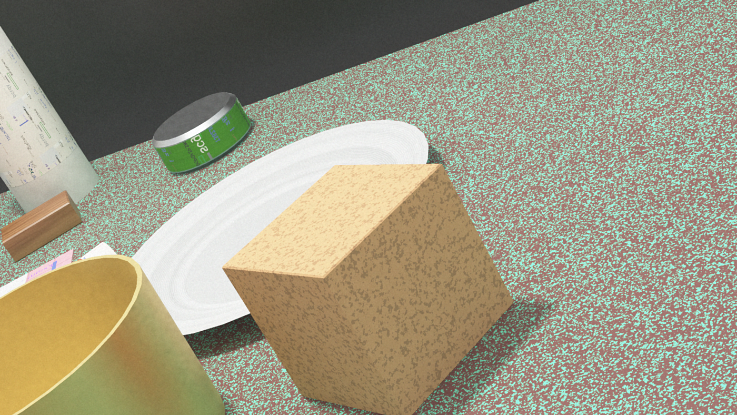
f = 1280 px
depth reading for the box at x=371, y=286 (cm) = 61.5
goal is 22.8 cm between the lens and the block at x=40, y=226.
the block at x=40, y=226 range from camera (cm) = 112.6
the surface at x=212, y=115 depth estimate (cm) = 110
